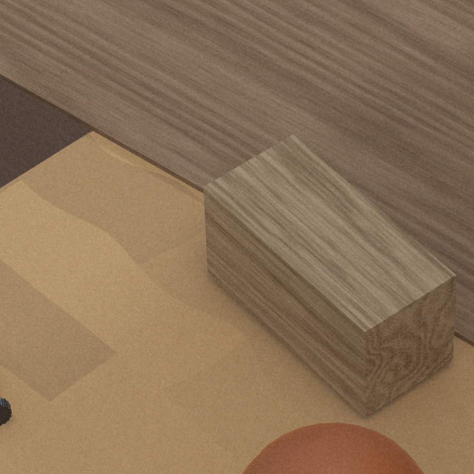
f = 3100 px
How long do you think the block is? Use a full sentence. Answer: The longest visible dimension of the block is 8.4 cm.
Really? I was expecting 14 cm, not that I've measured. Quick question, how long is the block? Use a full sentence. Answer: Along its longest axis, the block measures 8.4 cm.
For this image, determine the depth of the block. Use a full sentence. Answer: The block has a depth from the camera of 87.8 cm.
